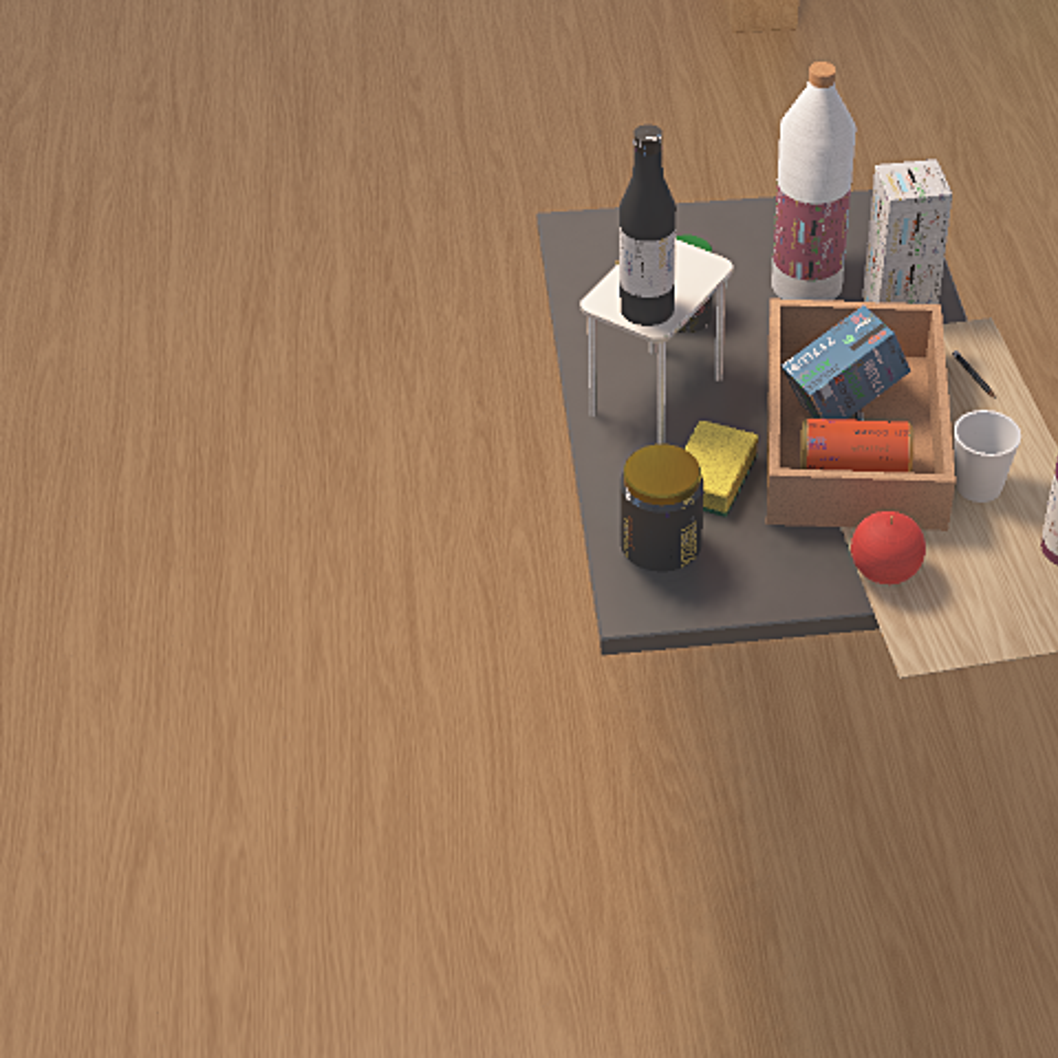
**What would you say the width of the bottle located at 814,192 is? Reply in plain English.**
Maybe 0.08m.

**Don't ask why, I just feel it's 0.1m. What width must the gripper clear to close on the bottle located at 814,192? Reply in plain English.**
Maybe 0.08m.

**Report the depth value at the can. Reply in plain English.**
The depth is 2.35m.

